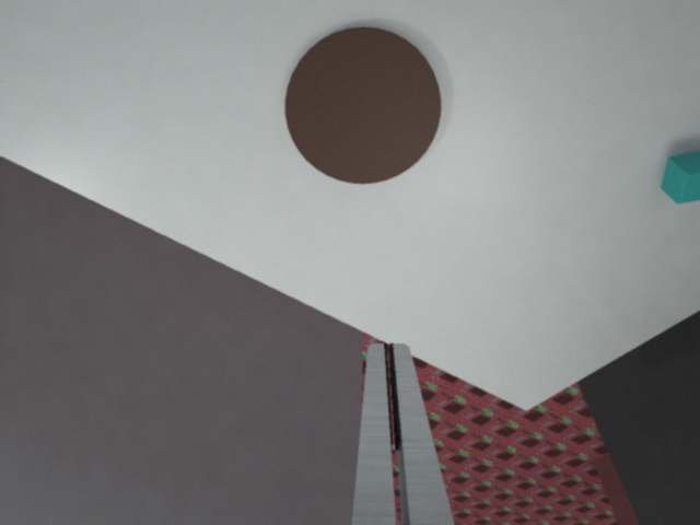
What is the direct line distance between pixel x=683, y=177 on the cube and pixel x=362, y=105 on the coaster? Around 21.1 centimeters, point to point.
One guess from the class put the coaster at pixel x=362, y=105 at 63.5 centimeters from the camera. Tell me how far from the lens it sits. 27.7 centimeters or so.
